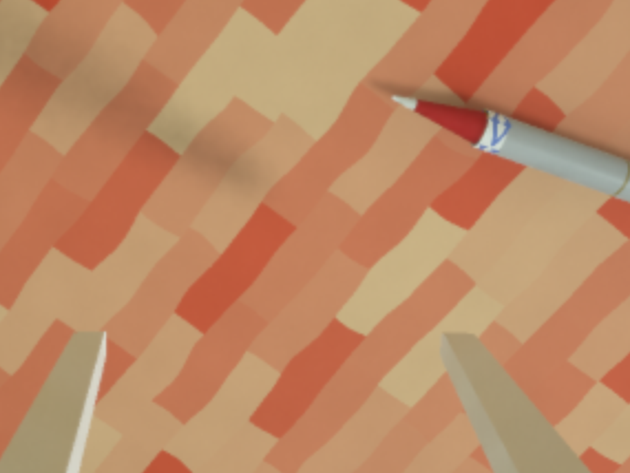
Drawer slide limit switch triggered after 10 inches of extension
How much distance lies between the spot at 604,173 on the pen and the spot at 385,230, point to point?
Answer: 2 inches
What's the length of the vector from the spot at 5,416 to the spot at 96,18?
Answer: 4.2 inches
